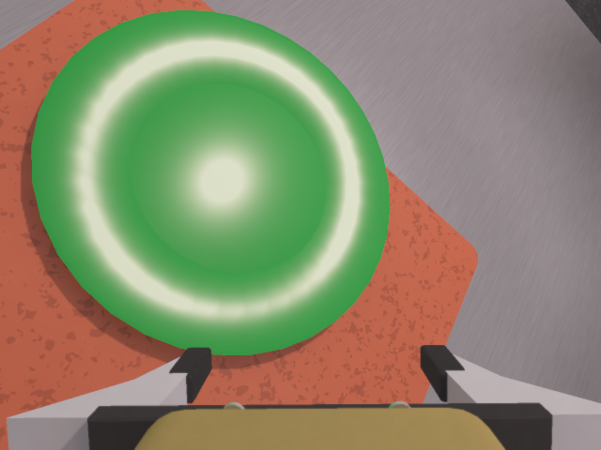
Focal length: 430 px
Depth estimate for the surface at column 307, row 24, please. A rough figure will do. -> Around 15 inches
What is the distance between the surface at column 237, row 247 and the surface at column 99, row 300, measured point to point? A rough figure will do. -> Around 4 inches
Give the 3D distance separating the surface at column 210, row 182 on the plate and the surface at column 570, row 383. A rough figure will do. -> Around 15 inches
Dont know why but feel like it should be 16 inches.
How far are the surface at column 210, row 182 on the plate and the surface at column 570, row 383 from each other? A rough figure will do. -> Around 15 inches
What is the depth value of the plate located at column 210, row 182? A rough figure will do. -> Around 12 inches
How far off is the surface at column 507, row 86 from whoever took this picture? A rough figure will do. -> Around 19 inches
